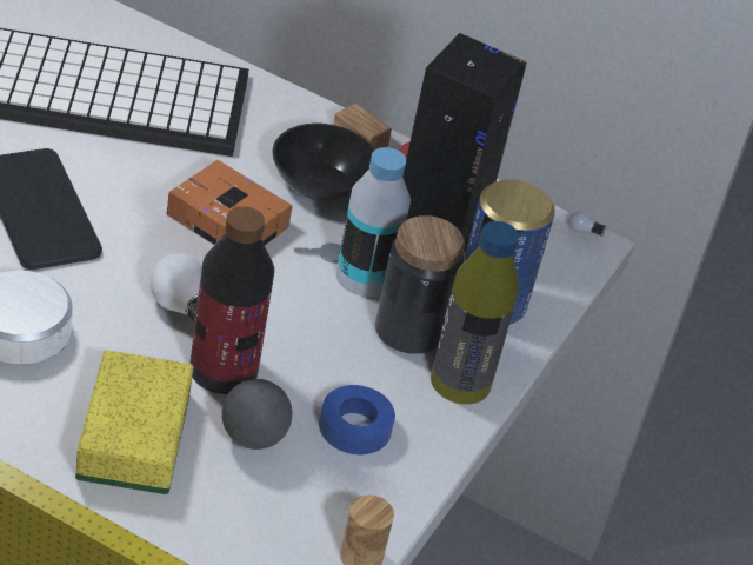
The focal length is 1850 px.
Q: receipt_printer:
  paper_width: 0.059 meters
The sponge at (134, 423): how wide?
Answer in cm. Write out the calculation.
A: Depth ≈ 145.3 cm
Opposite edges: (87, 412), (181, 431)
Size in the image = sqrt((181 - 87)^2 + (431 - 412)^2) = 96 px
Actual size = depth * size in the image / focal length = 145.3 * 96 / 1850 = 7.5 cm
